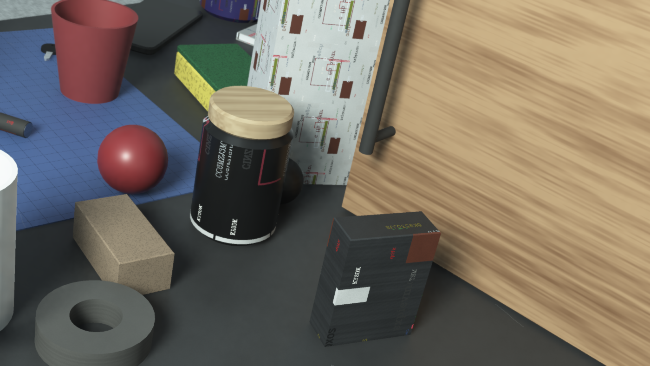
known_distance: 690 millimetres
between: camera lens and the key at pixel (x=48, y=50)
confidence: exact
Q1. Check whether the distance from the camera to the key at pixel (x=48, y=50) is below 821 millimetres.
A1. yes

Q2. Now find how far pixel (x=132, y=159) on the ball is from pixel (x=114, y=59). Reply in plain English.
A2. 131 millimetres

